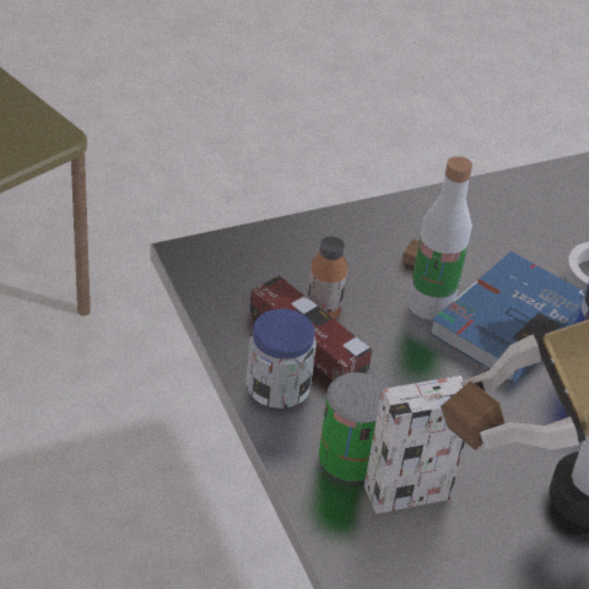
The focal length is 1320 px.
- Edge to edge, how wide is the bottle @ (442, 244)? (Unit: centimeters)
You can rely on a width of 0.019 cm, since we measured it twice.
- I think there's been a mix-up: it looks like 6 cm, not 0.019 cm.
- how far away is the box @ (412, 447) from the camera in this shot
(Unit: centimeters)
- 141 cm.
